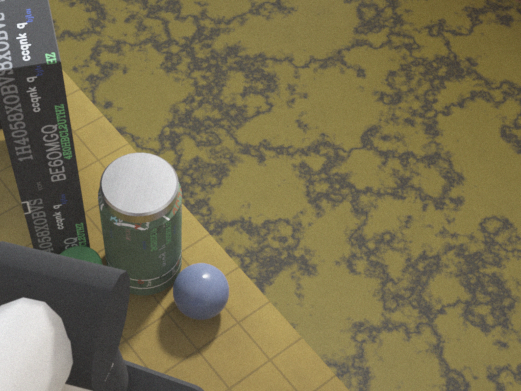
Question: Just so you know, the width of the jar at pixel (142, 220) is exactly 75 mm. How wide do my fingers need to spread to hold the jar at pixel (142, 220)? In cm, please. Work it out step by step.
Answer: True size ~ 7.5 cm (your figure)
So the width is 7.5 cm.
